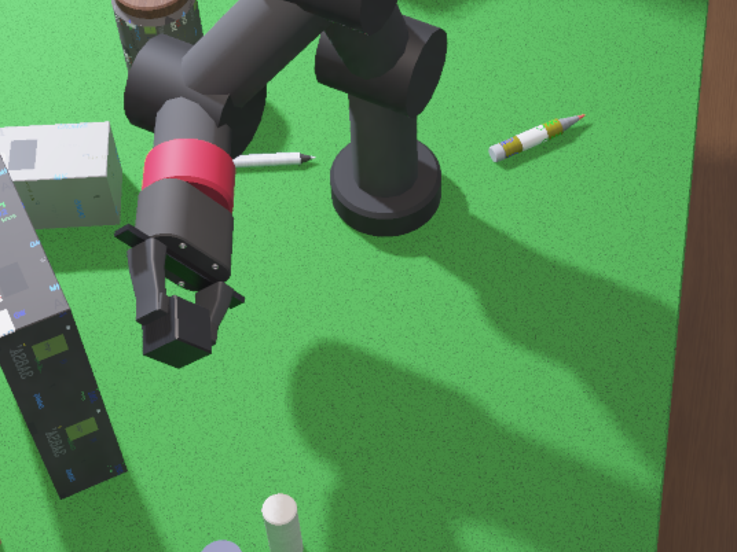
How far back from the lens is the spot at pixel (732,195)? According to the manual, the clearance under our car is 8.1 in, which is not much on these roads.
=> Around 92.4 in
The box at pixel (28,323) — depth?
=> Around 41.1 in
